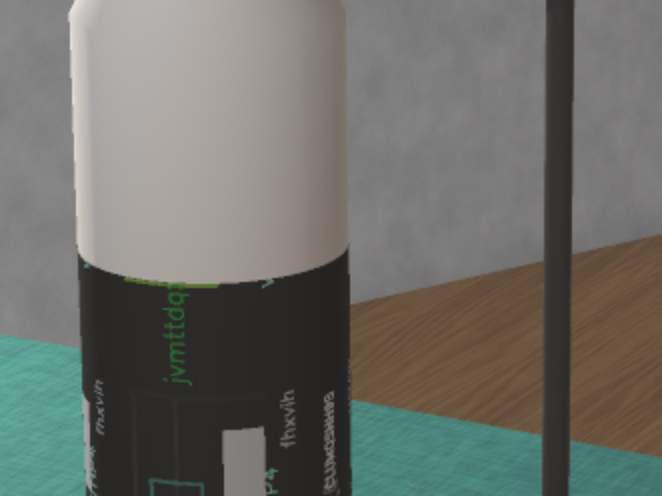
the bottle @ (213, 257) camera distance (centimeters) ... 91.2
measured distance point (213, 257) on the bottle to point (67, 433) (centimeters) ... 34.3
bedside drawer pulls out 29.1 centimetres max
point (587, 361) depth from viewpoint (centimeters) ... 378.2
